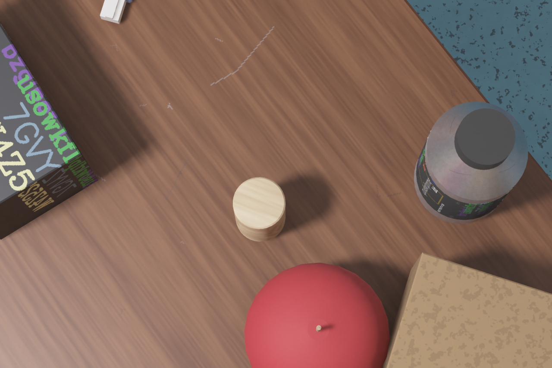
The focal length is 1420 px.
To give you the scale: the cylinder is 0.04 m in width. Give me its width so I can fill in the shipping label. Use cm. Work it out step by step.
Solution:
Real size = 4.0 cm, as given
There's nothing to calculate: the width is 4.0 cm.
